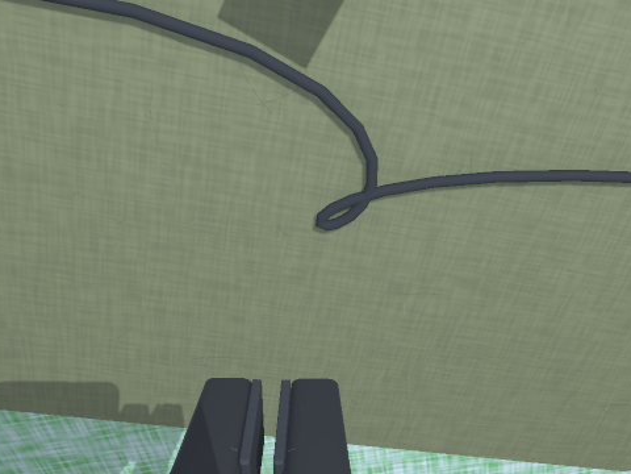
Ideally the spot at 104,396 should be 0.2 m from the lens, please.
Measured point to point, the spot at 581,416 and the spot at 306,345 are 0.176 m apart.
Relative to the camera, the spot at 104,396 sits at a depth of 0.322 m.
